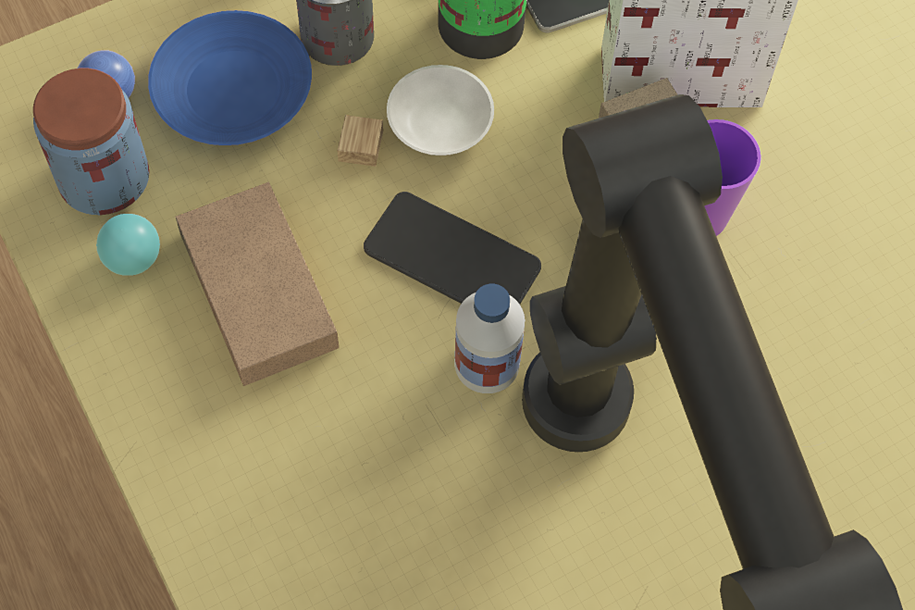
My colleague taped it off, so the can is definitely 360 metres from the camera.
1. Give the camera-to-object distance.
It looks closer to 1.5 metres, so I'd double-check that 360 metres.
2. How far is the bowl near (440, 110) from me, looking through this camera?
approx. 1.5 metres
